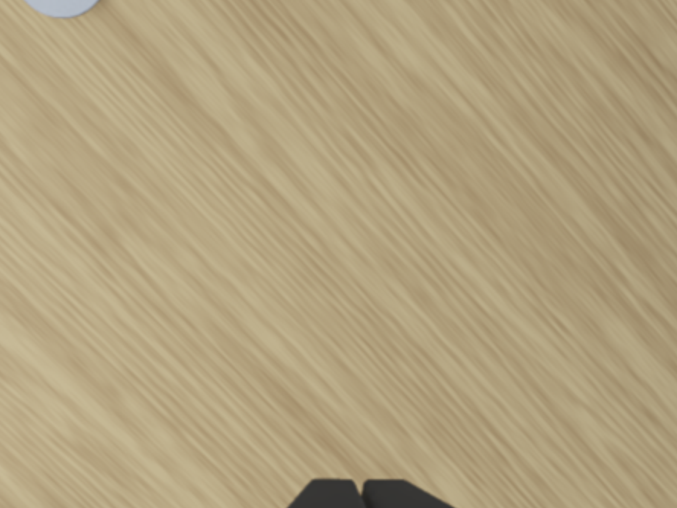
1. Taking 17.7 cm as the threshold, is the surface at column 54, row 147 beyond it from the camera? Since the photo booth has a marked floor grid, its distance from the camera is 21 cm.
yes
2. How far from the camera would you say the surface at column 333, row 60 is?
21.2 cm.
